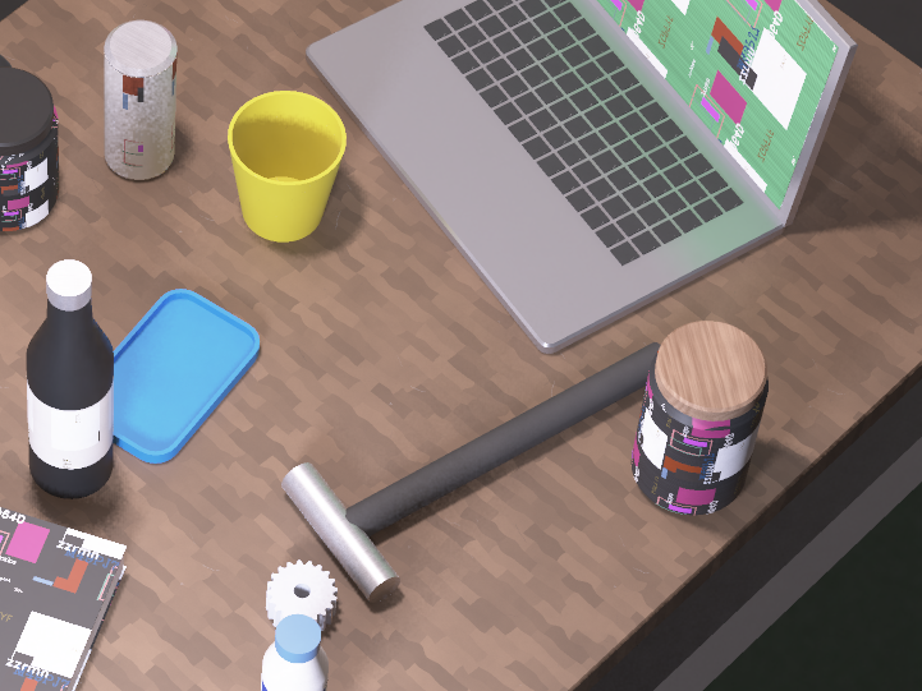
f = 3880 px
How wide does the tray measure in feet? Roughly 0.3 ft.
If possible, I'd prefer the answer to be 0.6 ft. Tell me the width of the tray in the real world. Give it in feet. Roughly 0.3 ft.
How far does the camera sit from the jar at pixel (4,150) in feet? Roughly 9.2 ft.
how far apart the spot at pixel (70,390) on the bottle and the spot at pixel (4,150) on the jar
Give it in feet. Roughly 0.8 ft.
